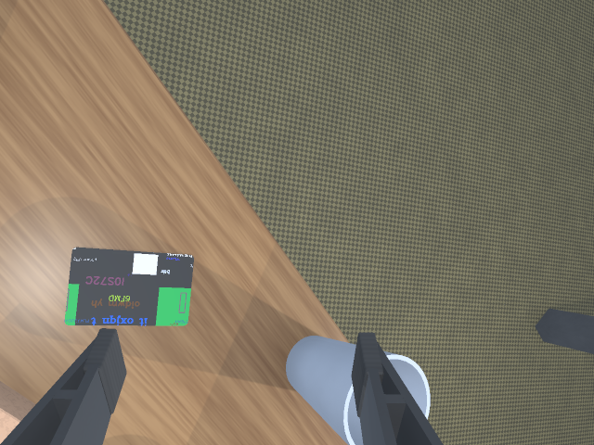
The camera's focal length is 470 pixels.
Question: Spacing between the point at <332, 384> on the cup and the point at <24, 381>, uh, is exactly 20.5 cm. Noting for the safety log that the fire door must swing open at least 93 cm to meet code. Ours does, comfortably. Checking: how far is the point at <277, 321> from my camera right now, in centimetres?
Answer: 38.9 cm

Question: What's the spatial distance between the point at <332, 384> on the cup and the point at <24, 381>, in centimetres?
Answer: 20.5 cm

